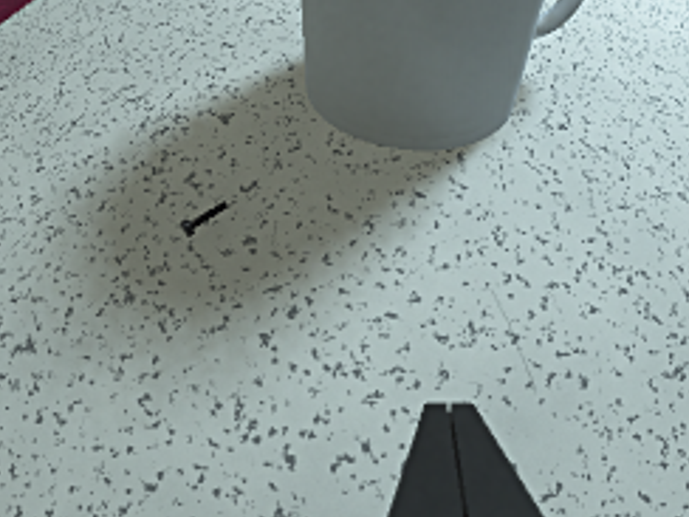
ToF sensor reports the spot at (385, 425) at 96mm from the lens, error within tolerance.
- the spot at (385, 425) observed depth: 96mm
